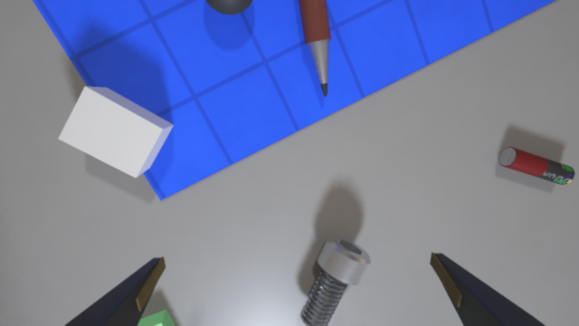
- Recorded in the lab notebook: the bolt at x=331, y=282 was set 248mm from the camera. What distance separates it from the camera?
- The camera depth at the bolt at x=331, y=282 is 248mm.
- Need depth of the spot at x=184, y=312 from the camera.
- The spot at x=184, y=312 has a depth from the camera of 266mm.
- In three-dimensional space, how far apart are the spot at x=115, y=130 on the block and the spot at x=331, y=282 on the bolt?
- Between the spot at x=115, y=130 on the block and the spot at x=331, y=282 on the bolt, the distance is 192mm.
